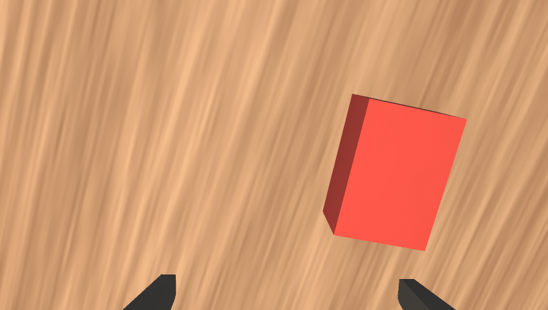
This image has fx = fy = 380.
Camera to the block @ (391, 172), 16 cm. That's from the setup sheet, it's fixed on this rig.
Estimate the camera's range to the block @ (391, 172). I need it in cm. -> 16 cm.
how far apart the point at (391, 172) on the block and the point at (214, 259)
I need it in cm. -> 9.8 cm.
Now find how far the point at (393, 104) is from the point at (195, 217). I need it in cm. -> 10.6 cm.
